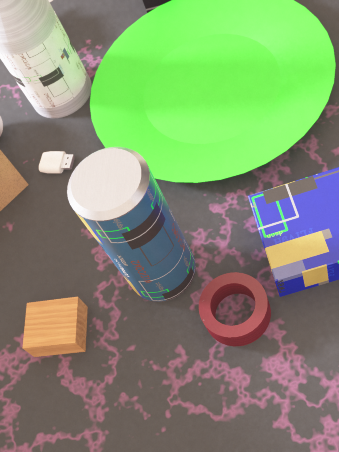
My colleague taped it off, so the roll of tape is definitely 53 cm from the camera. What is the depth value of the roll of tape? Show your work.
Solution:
Depth = 53.0 cm (as stated)
So the depth is 53.0 cm.
